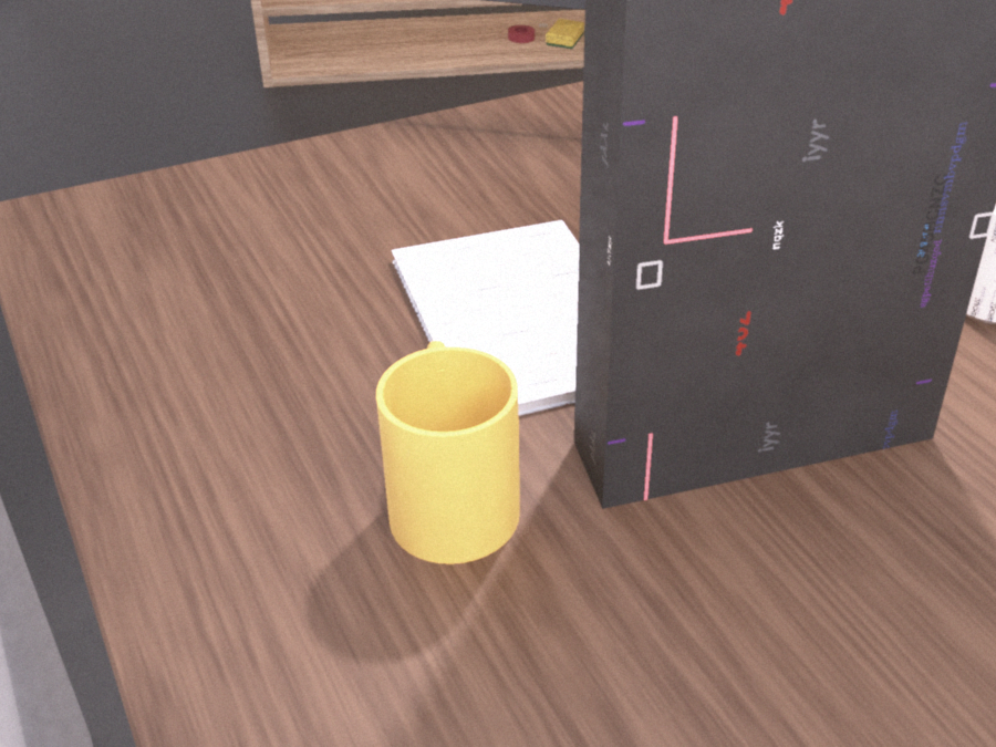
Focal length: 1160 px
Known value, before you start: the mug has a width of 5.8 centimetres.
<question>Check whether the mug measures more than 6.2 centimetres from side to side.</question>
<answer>No.</answer>
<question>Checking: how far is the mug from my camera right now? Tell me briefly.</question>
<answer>The camera is separated from the mug by 49.2 centimetres.</answer>
